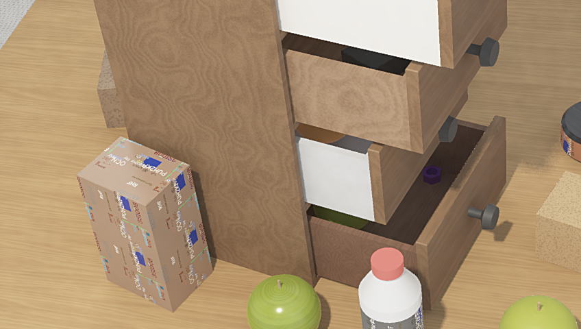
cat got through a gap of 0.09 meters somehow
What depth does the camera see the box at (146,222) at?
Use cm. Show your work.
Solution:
Actual span ≈ 18.8 cm
Edge pixels: (123, 137), (174, 310)
Span in the image = √((174 - 123)² + (310 - 137)²) = 180 px
Focal length ≈ 1320 px
Depth = focal length × actual span / span in the image = 1320 × 18.8 / 180 = 137.9 cm
